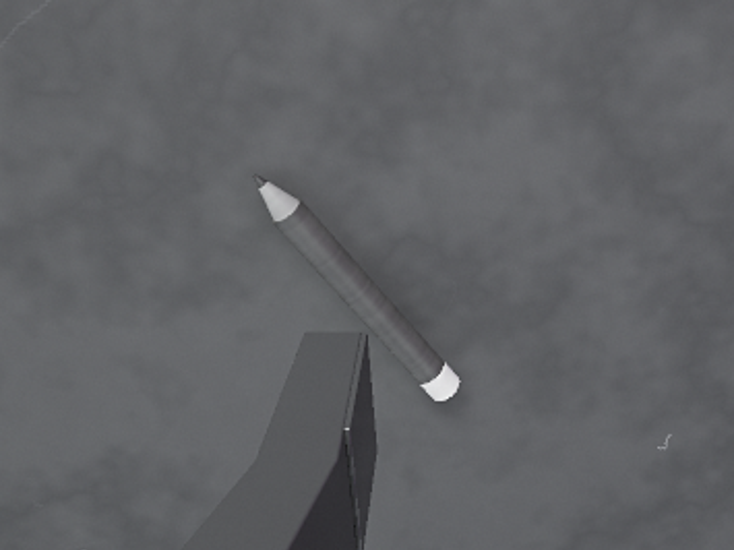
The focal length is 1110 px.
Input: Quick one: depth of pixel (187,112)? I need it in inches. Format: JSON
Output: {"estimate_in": 12.9}
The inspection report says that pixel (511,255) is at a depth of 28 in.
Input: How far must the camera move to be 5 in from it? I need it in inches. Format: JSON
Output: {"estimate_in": 23}
